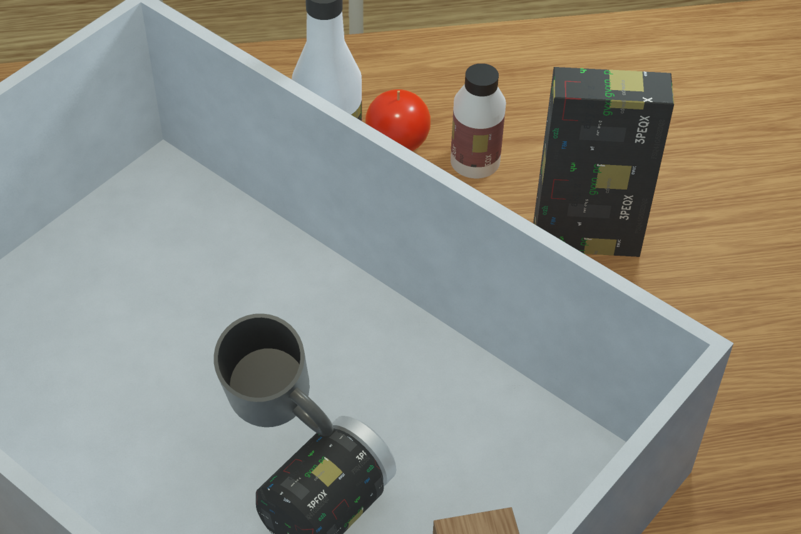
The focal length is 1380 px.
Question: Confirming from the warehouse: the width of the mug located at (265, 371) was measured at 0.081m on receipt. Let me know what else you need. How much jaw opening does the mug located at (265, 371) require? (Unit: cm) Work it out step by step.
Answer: Actual size ≈ 8.1 cm (as stated)
There's nothing to calculate: the width is 8.1 cm.
